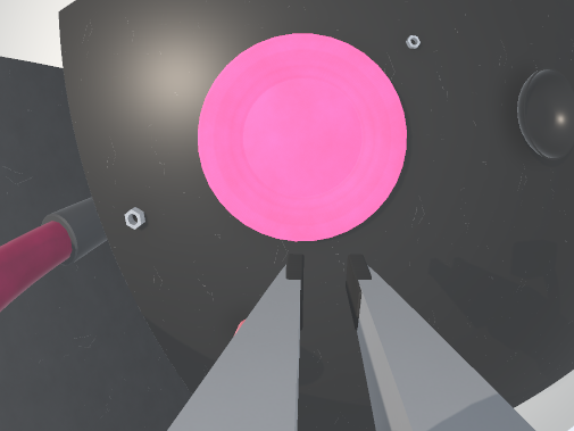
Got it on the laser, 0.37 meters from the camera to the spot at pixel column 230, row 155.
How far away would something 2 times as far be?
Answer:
0.74 meters
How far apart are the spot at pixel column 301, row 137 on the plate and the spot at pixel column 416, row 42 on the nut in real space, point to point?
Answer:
Around 0.205 meters
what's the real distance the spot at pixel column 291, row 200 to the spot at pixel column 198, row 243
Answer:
Around 0.147 meters
